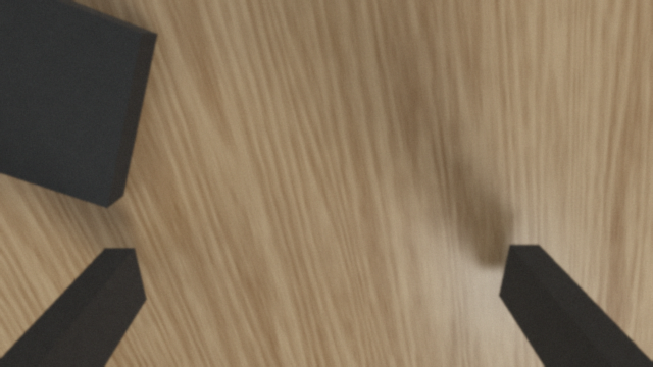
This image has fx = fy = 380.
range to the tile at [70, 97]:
9.4 centimeters
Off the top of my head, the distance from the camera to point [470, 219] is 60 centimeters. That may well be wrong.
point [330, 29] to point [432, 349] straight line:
10.8 centimeters
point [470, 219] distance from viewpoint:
11.4 centimeters
